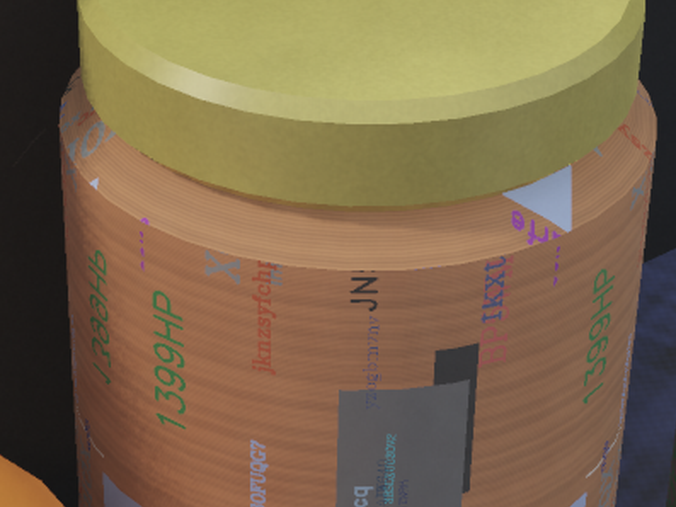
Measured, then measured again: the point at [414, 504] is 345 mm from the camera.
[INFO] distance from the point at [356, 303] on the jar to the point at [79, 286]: 53 mm
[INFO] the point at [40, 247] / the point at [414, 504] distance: 92 mm
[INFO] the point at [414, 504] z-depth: 345 mm
